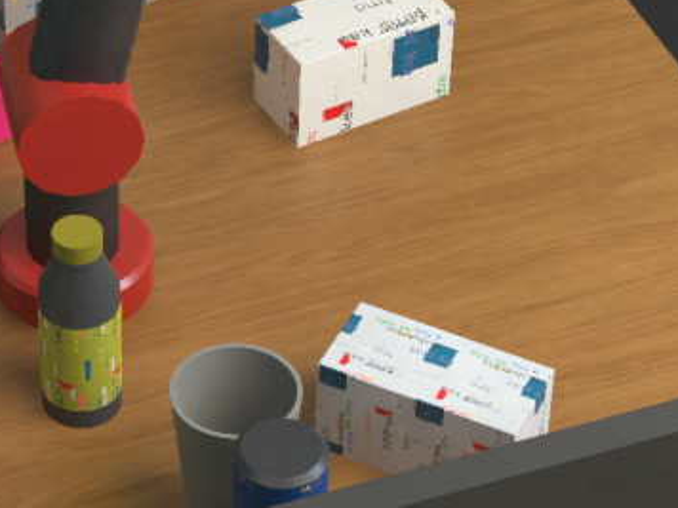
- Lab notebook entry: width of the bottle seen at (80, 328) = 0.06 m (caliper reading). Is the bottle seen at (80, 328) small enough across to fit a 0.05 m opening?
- No
